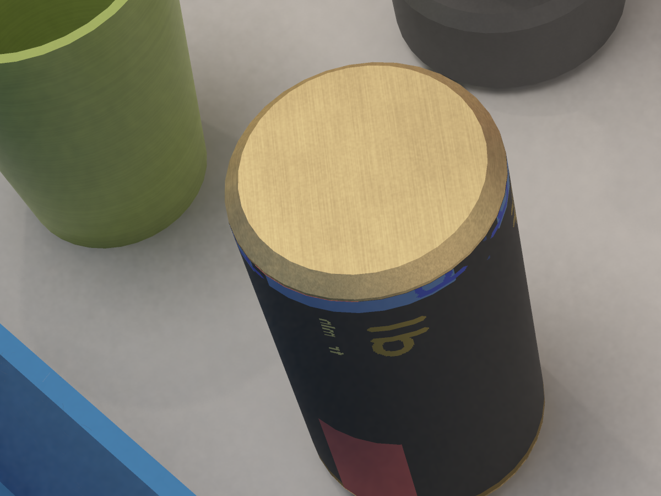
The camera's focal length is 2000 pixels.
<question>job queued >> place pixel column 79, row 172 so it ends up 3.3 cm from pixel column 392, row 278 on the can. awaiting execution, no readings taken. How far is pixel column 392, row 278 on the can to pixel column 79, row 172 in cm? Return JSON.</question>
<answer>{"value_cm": 15.1}</answer>
